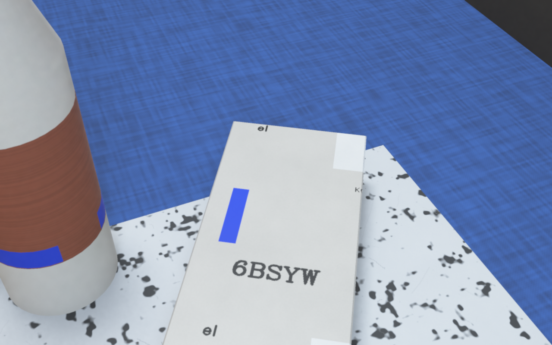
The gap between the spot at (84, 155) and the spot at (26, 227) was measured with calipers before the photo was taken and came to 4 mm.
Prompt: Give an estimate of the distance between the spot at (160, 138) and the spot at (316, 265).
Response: About 17.2 cm

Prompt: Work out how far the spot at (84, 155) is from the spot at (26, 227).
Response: It looks closer to 4 cm, so I'd double-check that 4 mm.

